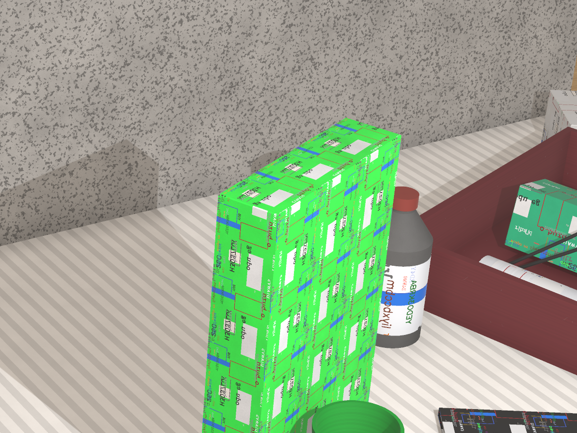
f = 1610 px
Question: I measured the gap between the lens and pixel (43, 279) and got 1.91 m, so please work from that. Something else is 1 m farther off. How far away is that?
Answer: 2.91 m

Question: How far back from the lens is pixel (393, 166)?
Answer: approximately 1.51 m

